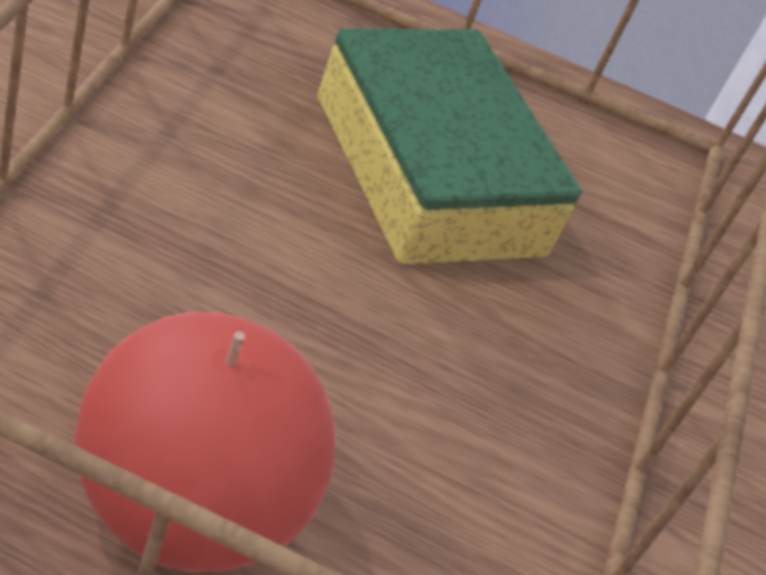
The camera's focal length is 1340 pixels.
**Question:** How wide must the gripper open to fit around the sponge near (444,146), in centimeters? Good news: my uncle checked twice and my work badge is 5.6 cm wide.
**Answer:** Looks like 7 cm.

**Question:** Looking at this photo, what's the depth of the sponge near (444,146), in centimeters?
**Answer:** It's roughly 45 cm from the lens.

